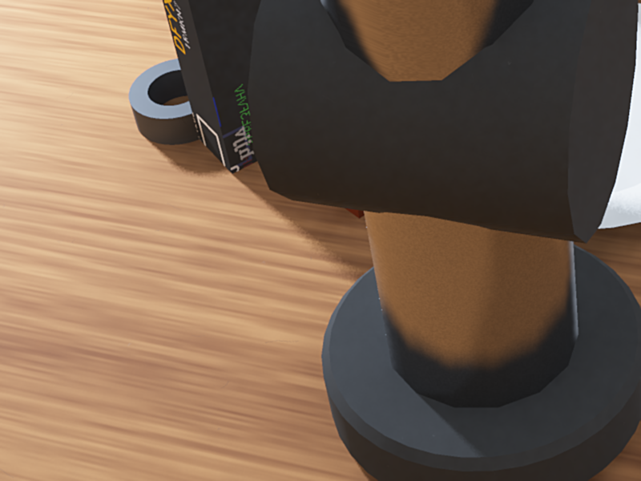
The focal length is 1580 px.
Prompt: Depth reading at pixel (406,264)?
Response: 0.616 metres, roughly.

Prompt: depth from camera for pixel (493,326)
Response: It's 0.627 metres away.

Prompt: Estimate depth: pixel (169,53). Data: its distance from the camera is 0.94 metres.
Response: Using the given value, 0.94 metres.

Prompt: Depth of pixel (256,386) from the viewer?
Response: That's 0.739 metres.

